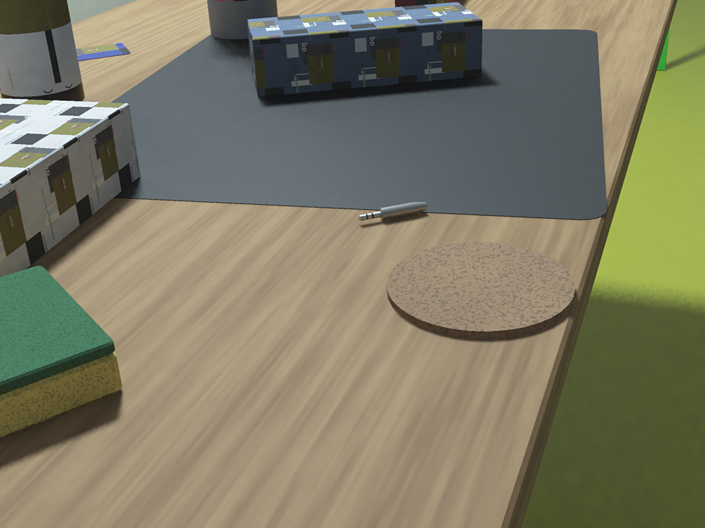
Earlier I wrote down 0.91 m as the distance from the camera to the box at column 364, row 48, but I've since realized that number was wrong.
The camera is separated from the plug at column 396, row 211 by 0.549 m.
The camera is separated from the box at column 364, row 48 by 0.785 m.
